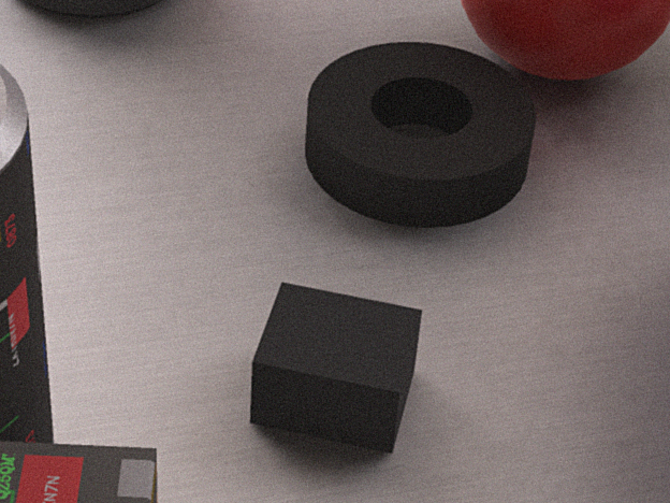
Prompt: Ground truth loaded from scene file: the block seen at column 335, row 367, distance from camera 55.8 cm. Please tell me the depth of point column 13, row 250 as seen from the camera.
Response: about 45.4 cm

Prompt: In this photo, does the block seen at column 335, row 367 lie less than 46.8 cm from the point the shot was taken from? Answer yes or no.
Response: no

